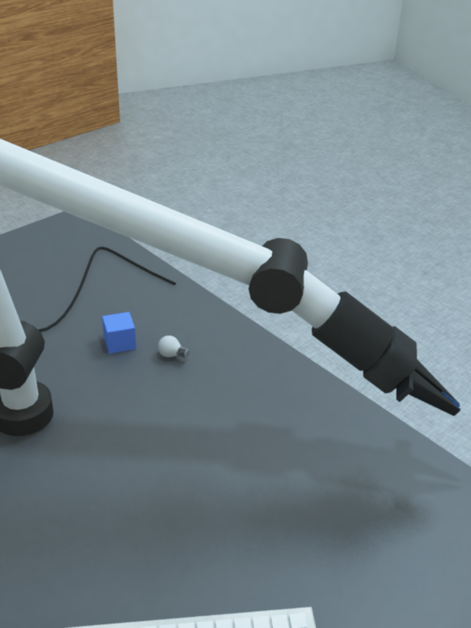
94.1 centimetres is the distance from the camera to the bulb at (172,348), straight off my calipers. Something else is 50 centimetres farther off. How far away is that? 144.1 centimetres.
